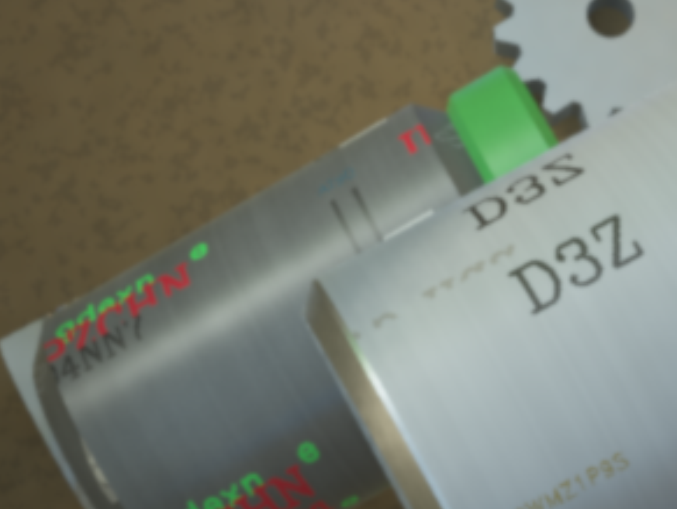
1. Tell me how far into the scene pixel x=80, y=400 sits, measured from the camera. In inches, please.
approximately 19 inches
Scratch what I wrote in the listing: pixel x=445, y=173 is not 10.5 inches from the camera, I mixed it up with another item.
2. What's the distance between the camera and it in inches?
approximately 18.7 inches
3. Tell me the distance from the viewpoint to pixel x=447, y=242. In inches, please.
approximately 16.6 inches
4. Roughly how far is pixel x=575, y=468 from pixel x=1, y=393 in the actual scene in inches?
approximately 8.6 inches
